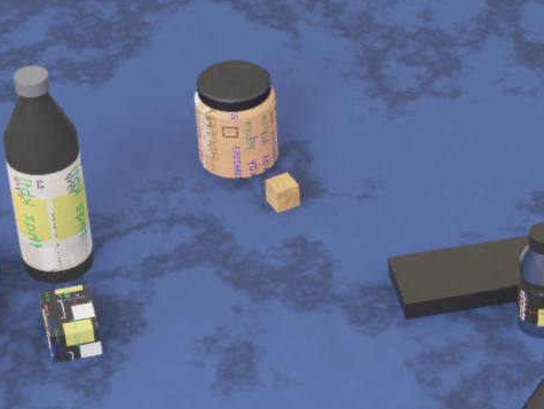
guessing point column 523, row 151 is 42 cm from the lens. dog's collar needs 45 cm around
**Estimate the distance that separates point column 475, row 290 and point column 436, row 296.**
From point column 475, row 290 to point column 436, row 296 it is 4 cm.

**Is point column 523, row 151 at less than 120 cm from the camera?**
no

